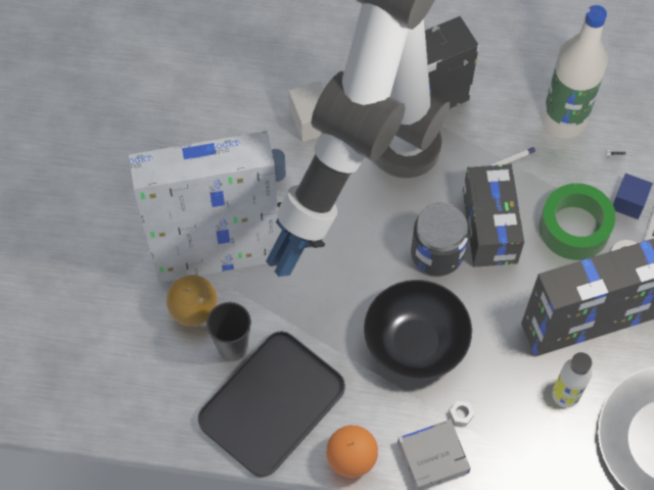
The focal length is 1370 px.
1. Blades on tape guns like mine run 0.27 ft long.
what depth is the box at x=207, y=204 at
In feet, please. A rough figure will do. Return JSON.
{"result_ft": 6}
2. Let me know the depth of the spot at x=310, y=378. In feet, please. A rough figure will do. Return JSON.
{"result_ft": 7}
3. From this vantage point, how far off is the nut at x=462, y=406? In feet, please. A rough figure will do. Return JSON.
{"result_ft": 7}
